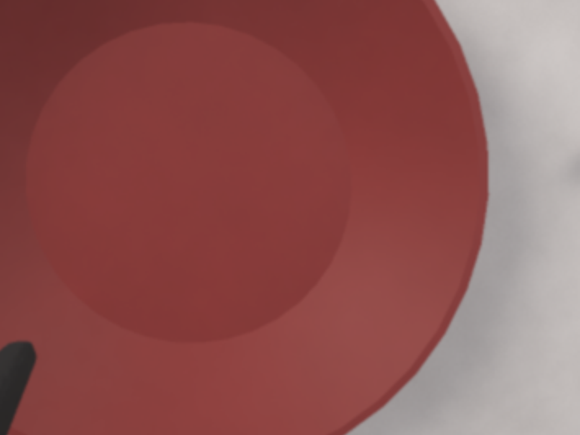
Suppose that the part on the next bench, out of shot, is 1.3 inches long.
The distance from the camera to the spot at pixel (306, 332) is 8.8 inches.
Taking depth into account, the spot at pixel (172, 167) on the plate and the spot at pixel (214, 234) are 0.9 inches apart.
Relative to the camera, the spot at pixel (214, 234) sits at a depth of 8.6 inches.
